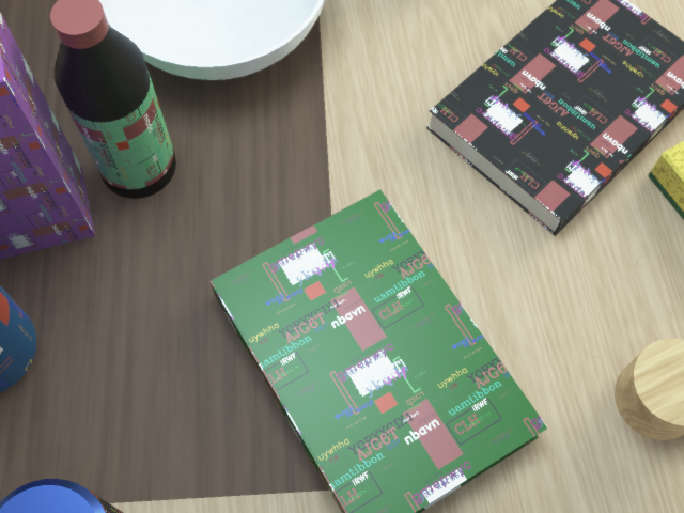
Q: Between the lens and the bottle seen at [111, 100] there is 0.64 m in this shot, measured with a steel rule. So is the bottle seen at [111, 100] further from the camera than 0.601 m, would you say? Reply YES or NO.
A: YES
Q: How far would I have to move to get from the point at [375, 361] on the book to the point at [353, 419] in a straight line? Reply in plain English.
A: It comes to 0.048 m.
